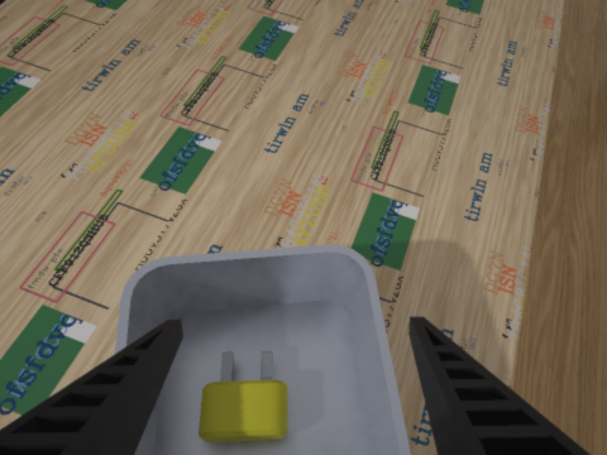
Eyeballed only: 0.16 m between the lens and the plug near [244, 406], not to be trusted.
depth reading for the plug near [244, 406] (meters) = 0.244
